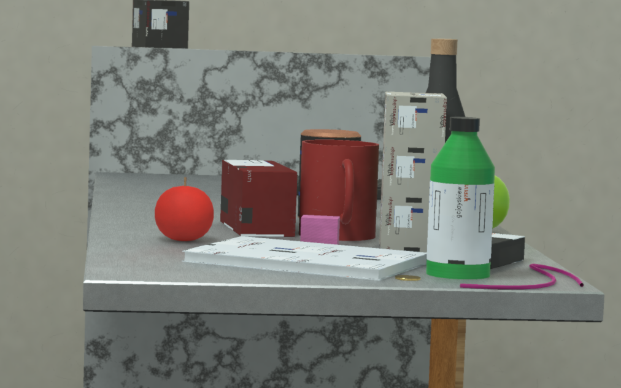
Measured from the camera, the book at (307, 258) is 2.01 meters away.
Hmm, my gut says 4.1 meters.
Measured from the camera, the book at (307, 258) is 2.01 meters away.
